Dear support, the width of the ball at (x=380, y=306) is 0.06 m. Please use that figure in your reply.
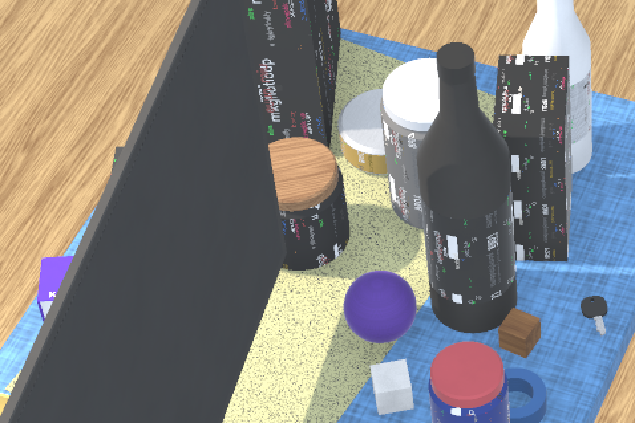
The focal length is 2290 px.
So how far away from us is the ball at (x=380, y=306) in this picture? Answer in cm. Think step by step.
True size = 6.0 cm (given)
Endpoints: (344, 306), (416, 306)
Size in pixels = 416 - 344 = 72 px
Depth = focal length * true size / size in pixels = 2290 * 6.0 / 72 = 190.8 cm
